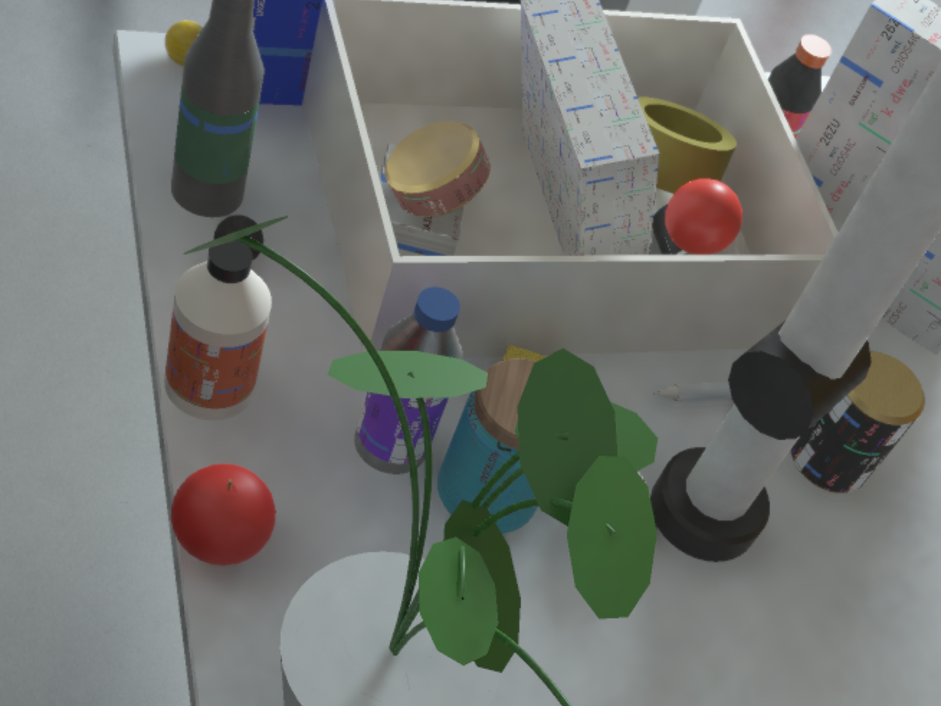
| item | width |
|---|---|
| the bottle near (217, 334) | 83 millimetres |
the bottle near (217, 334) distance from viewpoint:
1330 millimetres
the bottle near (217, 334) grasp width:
83 millimetres
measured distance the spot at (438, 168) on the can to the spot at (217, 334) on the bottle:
346 millimetres
